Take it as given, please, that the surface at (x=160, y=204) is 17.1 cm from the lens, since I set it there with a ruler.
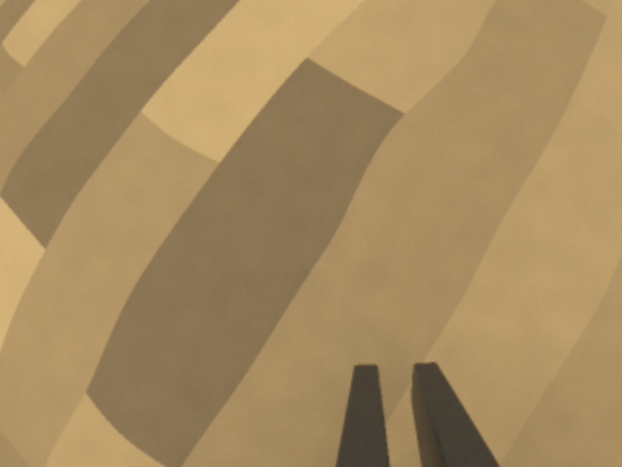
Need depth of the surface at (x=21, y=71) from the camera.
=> 20.5 cm
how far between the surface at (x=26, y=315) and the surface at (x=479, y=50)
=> 26.2 cm
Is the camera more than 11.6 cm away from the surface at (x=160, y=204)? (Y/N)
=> Y
